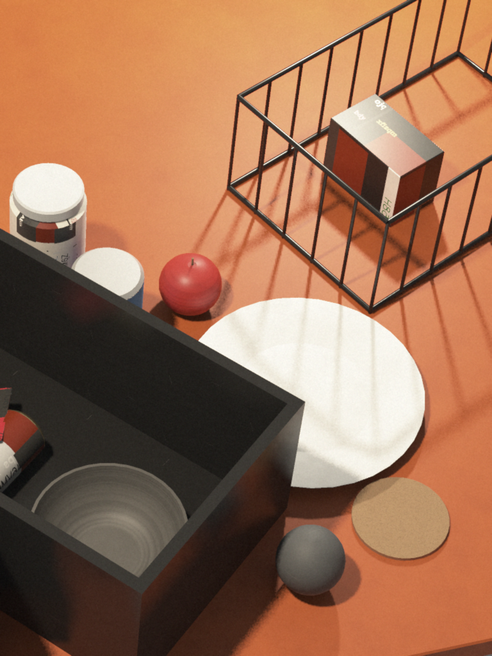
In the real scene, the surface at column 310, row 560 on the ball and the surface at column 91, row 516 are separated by 0.7 feet, point to point.
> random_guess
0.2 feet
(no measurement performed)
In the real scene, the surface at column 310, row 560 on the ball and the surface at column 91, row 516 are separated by 0.7 feet, point to point.
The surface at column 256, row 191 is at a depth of 7.3 feet.
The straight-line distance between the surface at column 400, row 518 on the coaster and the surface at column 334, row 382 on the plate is 0.6 feet.
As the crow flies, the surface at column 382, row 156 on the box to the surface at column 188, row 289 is 0.9 feet.
